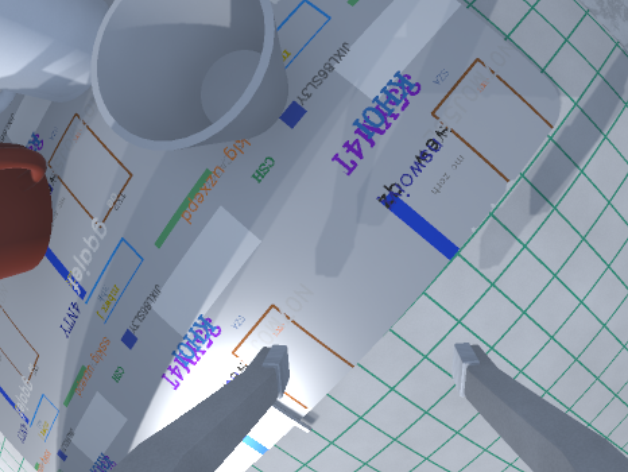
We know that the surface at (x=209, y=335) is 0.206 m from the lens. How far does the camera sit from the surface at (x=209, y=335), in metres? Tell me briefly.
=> 0.206 m, going by the figure you gave.
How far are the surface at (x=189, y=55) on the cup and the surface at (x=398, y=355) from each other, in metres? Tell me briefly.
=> Straight line: 0.18 m.
